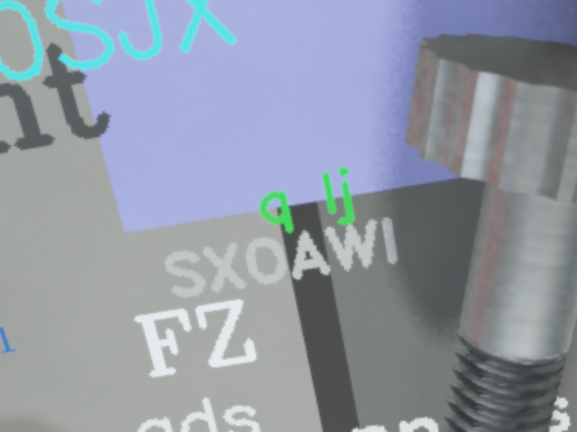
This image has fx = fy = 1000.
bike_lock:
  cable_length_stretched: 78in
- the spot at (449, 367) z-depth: 4.7in
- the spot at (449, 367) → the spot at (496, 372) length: 0.9in
